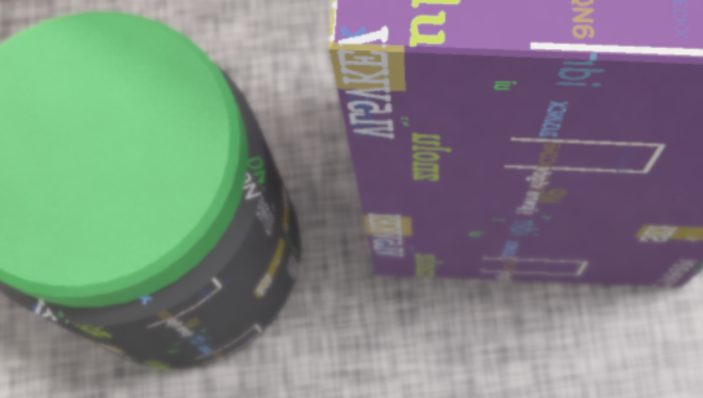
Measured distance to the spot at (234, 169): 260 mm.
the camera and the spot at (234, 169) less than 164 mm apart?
nope
